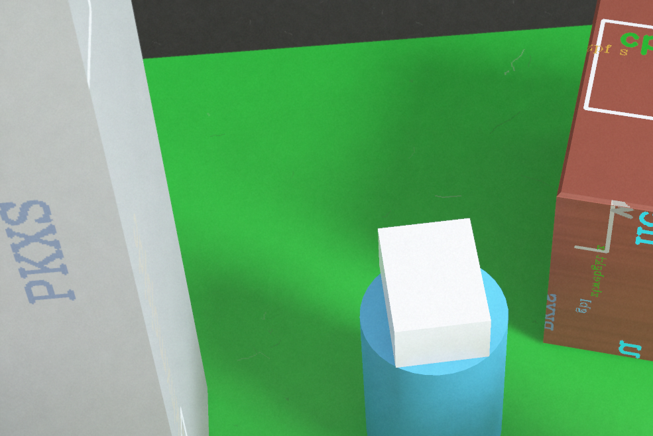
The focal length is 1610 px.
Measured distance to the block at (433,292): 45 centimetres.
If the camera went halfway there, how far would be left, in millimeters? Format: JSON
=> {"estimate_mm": 225}
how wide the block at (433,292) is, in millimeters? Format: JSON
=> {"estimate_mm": 28}
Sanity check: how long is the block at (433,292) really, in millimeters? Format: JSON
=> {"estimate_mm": 40}
